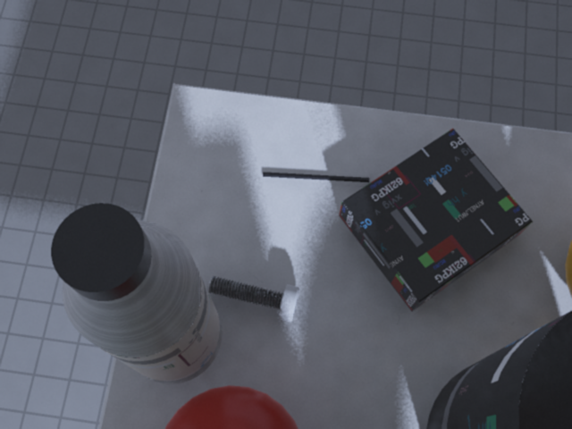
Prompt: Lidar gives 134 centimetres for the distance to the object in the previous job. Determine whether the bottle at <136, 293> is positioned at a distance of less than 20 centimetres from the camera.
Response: No.

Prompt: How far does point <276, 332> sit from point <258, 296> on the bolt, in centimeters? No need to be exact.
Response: Roughly 2 centimetres.

